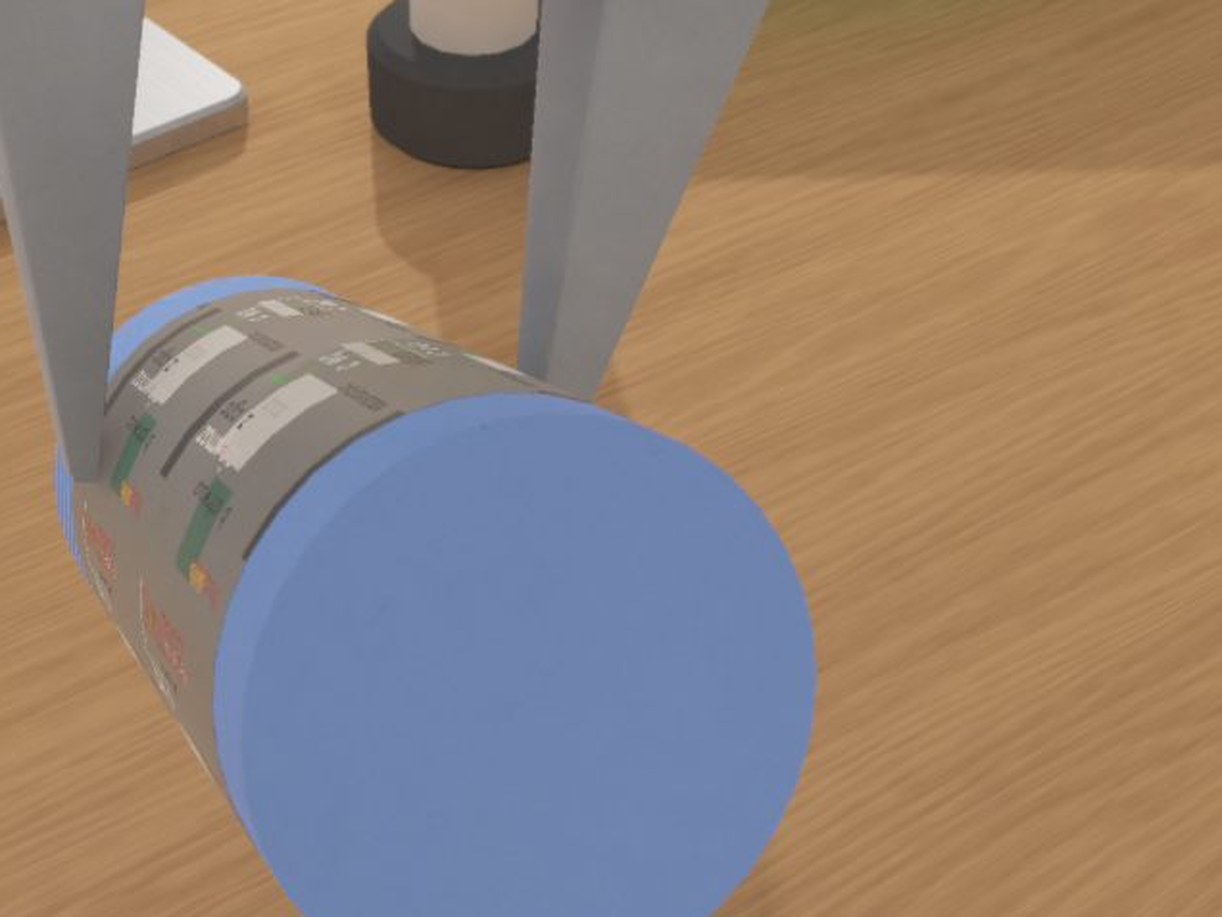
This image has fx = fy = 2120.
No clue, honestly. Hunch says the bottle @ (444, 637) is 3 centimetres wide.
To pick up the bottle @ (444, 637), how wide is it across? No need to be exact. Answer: 7 centimetres.
